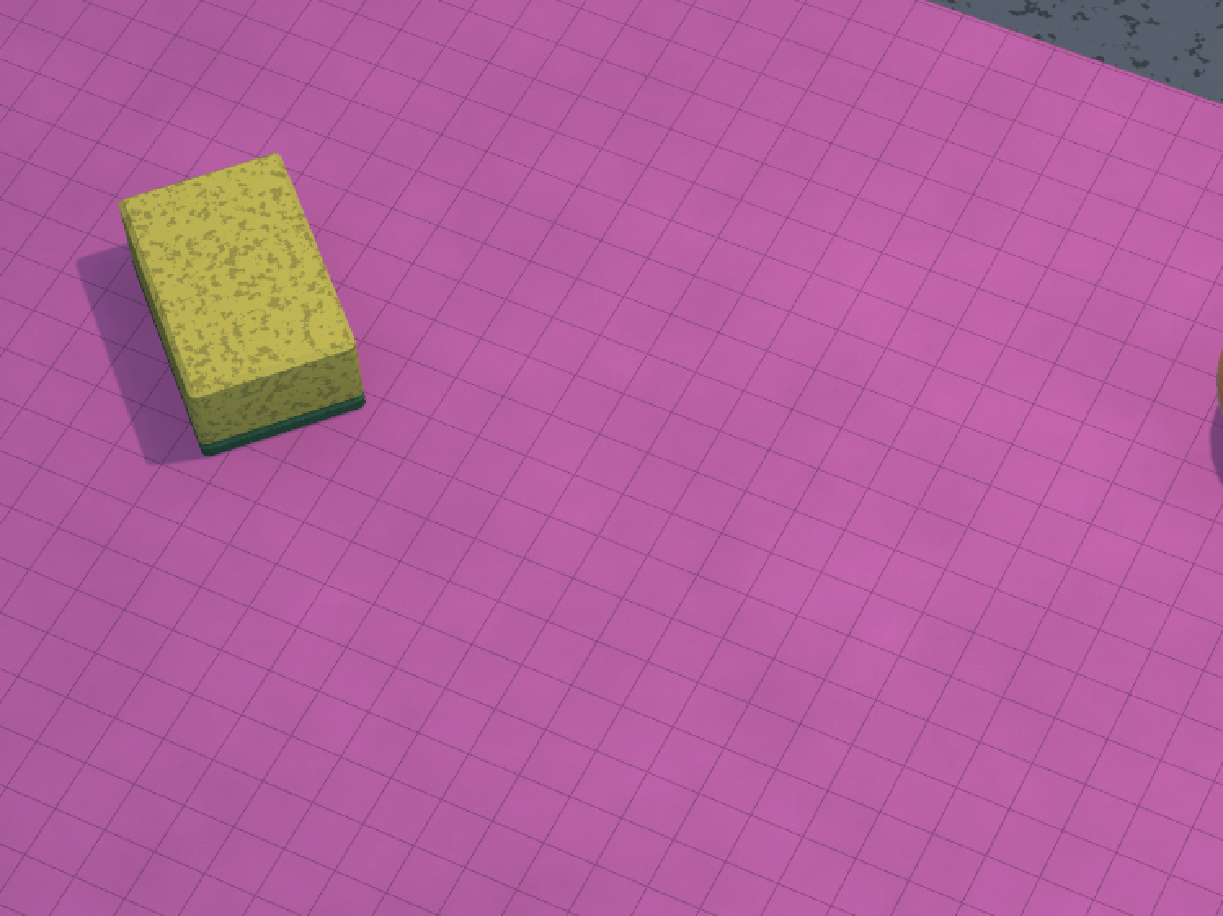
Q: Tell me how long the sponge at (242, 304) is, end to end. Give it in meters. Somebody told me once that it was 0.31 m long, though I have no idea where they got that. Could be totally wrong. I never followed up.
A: Roughly 0.09 m.
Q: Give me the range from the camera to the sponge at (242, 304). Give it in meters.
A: Somewhere near 1.3 m.
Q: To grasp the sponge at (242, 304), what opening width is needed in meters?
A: Around 0.06 m across.
